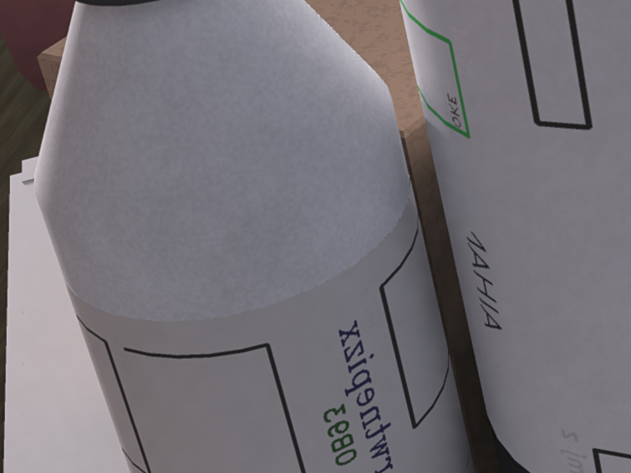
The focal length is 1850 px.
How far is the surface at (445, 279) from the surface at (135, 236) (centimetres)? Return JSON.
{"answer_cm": 7.5}
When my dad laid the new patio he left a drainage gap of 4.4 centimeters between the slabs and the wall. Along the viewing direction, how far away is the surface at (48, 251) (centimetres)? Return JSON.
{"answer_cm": 46.6}
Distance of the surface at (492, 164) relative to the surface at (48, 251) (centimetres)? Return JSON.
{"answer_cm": 22.8}
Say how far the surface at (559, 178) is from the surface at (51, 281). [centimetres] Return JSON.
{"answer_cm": 22.6}
